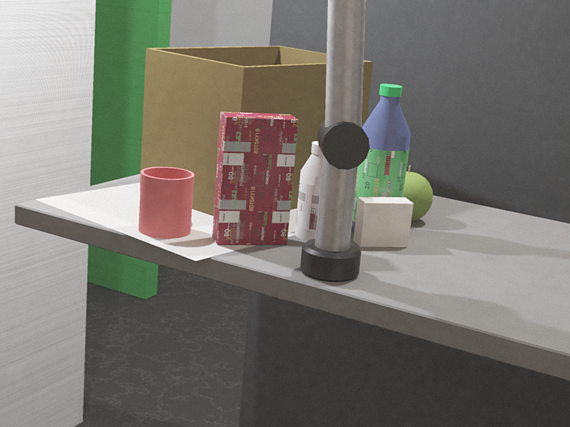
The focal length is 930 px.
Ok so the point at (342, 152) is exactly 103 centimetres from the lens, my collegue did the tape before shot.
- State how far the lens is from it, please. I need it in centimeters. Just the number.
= 103
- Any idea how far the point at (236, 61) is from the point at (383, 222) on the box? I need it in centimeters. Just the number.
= 41
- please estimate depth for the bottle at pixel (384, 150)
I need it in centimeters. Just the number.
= 122
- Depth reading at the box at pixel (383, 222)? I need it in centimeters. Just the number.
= 121
